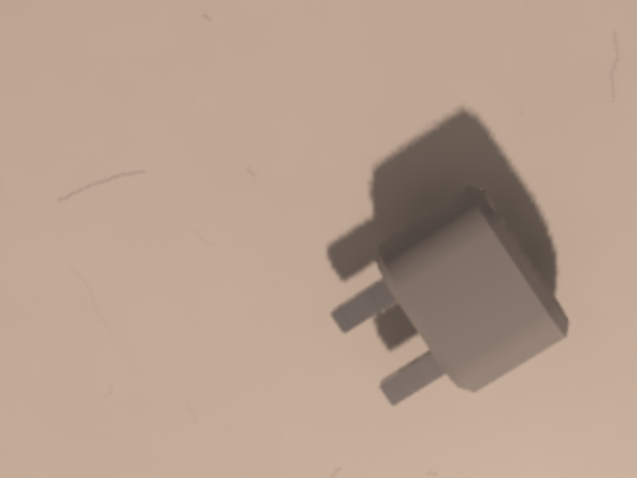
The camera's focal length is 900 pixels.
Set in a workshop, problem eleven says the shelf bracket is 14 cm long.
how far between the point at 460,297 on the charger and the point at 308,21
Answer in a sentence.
Between the point at 460,297 on the charger and the point at 308,21, the distance is 7.9 cm.

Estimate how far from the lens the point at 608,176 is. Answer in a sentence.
The distance between the lens and the point at 608,176 is 22.1 cm.

